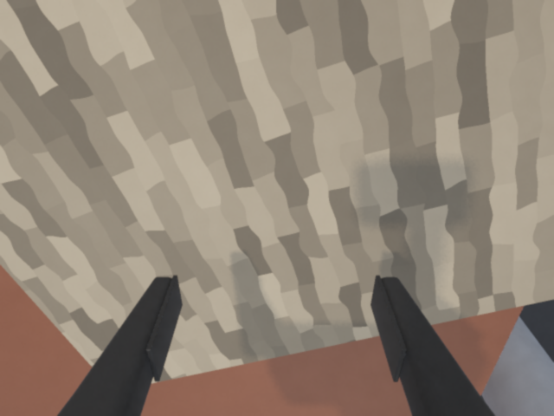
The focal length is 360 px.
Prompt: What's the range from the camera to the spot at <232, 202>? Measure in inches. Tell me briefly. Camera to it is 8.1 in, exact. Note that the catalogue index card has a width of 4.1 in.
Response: 8.1 in.

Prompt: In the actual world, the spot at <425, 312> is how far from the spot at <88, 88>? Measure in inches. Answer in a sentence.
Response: I get 9.5 in.

